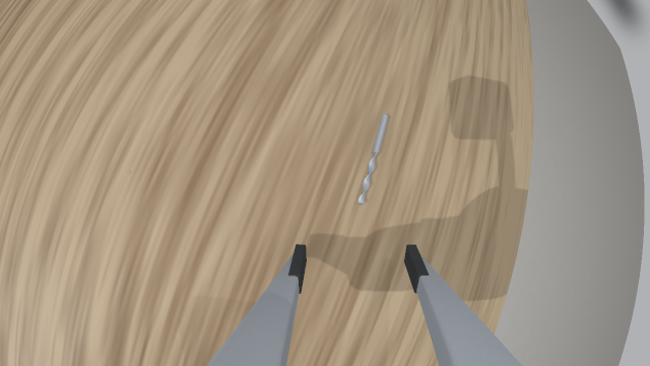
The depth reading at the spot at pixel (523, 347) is 47.2 in.
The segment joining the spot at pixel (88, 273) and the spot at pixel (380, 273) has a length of 6.5 in.
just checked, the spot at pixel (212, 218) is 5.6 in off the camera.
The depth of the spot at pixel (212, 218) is 5.6 in.
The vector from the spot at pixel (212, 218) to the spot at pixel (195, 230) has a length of 0.4 in.
